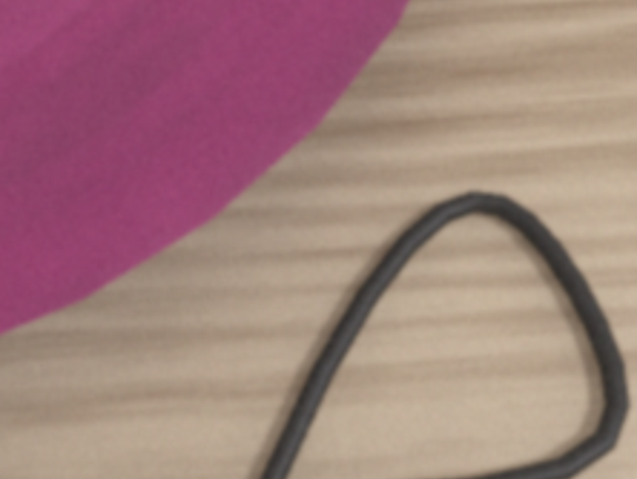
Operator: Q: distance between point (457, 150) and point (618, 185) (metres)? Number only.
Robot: 0.028
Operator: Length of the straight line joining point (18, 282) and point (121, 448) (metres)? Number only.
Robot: 0.031
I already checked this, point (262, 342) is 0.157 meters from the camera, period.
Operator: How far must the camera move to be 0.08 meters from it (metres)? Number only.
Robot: 0.077
